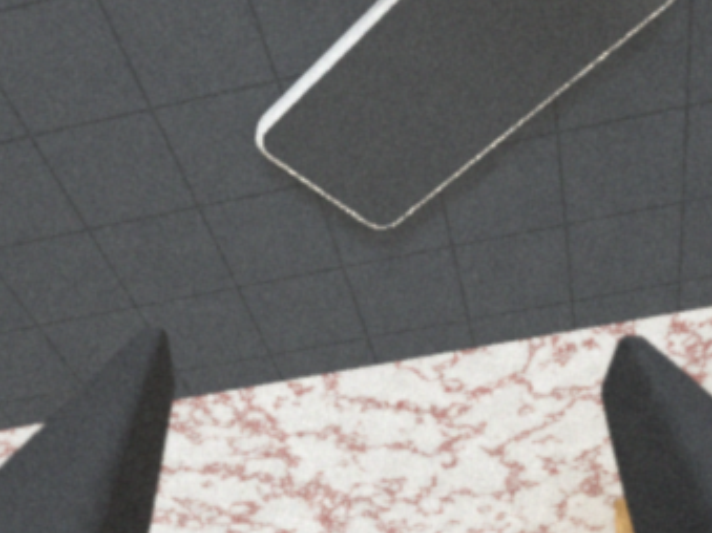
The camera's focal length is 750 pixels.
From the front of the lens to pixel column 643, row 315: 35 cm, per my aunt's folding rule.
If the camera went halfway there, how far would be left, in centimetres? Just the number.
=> 17.5
